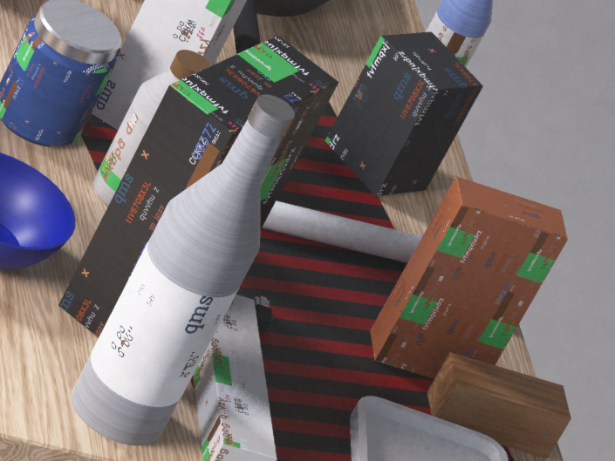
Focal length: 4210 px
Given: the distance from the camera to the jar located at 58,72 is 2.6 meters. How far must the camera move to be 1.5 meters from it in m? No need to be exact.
1.1
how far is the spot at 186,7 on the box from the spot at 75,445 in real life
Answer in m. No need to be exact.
0.4
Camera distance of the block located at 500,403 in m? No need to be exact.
2.6
